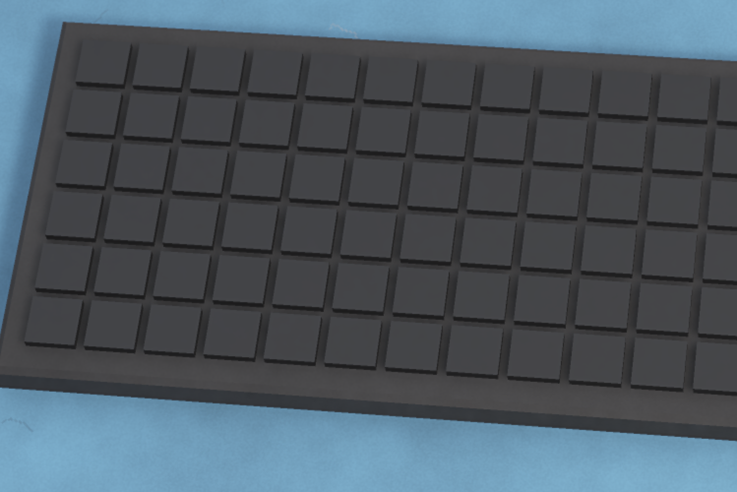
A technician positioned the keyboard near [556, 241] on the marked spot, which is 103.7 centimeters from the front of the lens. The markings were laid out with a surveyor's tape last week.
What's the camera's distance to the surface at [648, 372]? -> 101.2 centimeters
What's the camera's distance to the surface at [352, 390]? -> 102.3 centimeters
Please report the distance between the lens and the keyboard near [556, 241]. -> 103.7 centimeters
